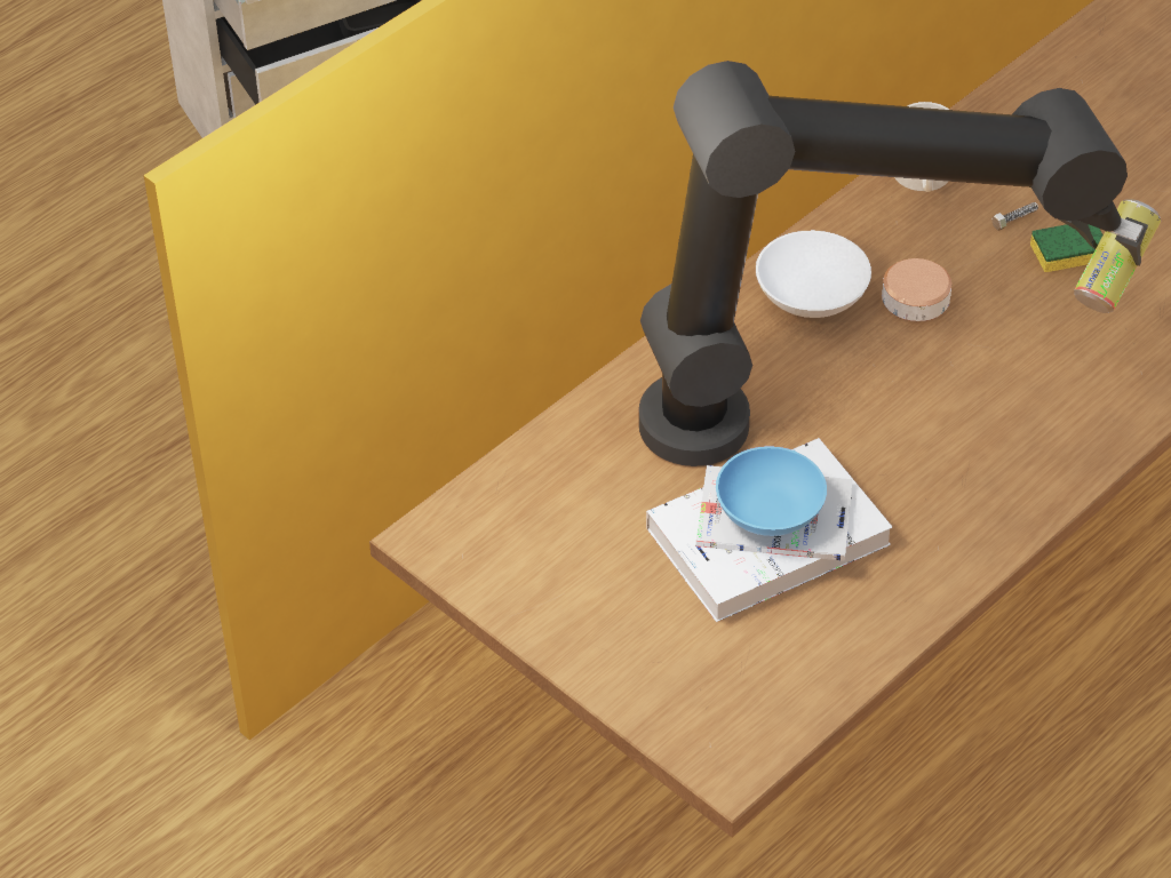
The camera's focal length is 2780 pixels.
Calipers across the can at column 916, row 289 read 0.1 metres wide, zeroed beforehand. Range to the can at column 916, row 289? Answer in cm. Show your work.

True size = 10.0 cm (from the question)
Edge pixels: (883, 289), (950, 289)
Size in pixels = 950 - 883 = 67 px
Depth = focal length * true size / size in pixels = 2780 * 10.0 / 67 = 414.9 cm
